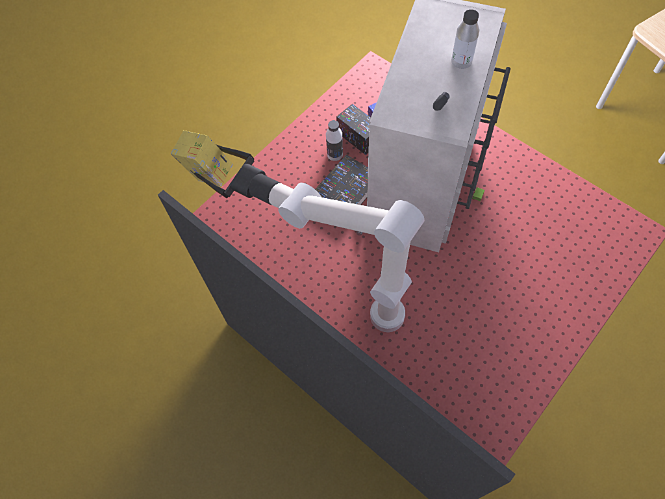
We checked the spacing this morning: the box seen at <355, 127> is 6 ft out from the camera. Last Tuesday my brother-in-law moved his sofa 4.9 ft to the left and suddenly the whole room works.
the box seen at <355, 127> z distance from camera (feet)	6
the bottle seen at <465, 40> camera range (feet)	4.3
